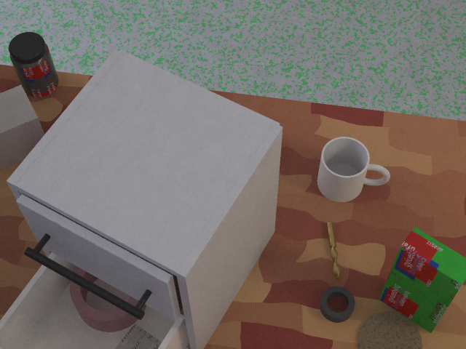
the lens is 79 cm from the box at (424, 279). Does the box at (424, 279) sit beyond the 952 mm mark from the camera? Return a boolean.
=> false
